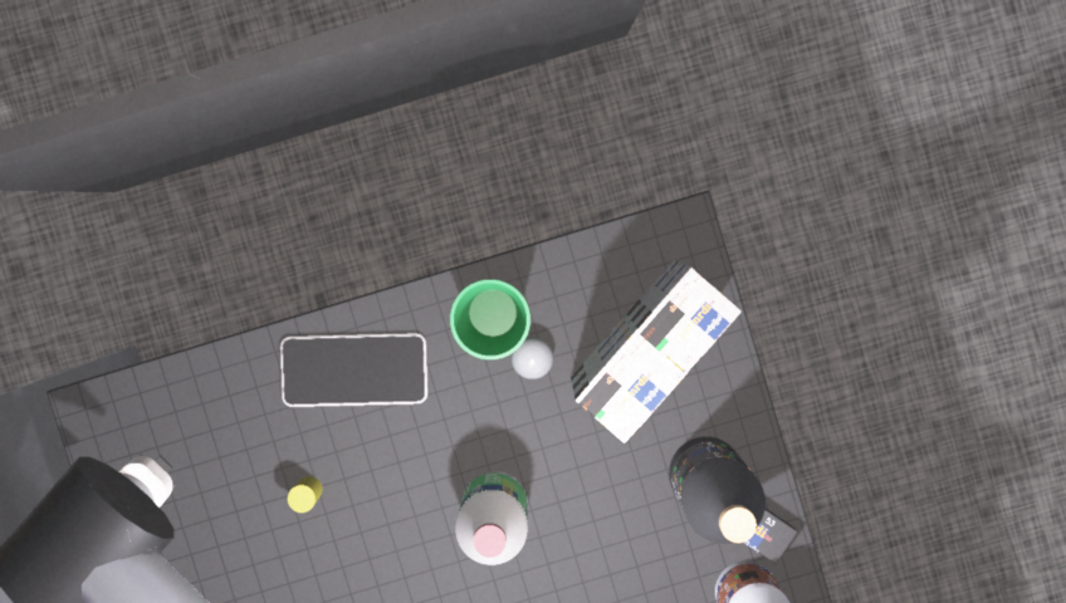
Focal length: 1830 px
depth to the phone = 186 cm
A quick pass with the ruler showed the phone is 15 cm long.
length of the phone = 15 cm
